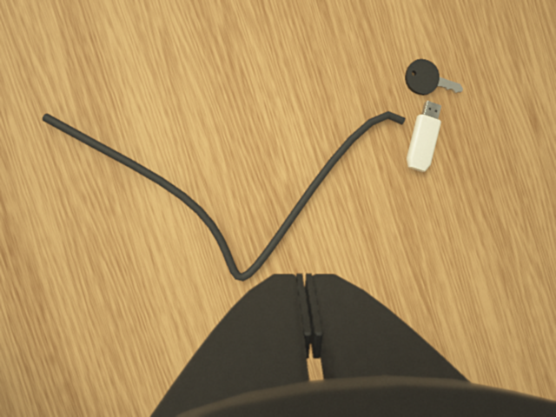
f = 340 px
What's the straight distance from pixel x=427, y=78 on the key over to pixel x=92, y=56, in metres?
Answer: 0.239 metres
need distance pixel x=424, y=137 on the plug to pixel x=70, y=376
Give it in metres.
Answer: 0.292 metres
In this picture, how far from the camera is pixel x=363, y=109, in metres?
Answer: 0.252 metres
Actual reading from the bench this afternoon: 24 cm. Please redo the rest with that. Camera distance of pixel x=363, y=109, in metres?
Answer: 0.24 metres
